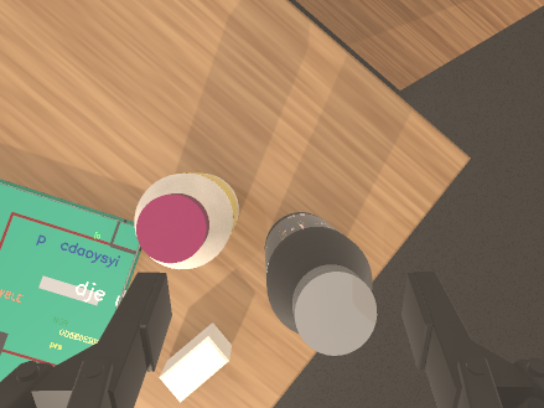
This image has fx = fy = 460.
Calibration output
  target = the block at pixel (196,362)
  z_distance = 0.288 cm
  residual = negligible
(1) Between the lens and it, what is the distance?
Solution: 0.288 cm can't be right. It looks like about 0.288 metres.
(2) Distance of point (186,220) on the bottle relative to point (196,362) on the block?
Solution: 0.12 metres
